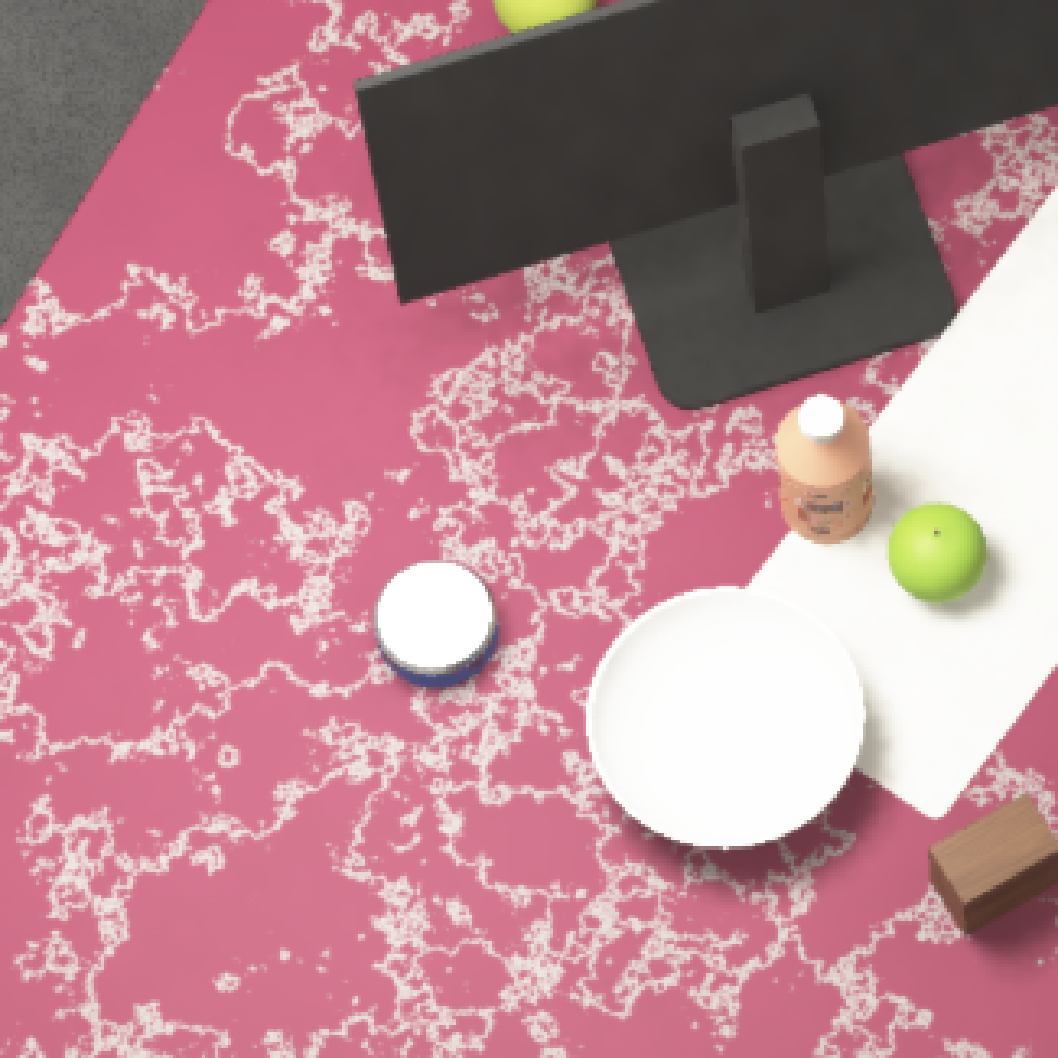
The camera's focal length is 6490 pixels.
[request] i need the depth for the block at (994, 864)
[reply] Approx. 4.36m
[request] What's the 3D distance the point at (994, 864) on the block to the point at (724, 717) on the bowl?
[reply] Approx. 0.24m
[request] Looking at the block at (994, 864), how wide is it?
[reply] Approx. 0.08m
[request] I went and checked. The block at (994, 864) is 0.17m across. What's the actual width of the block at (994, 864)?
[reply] 0.17m
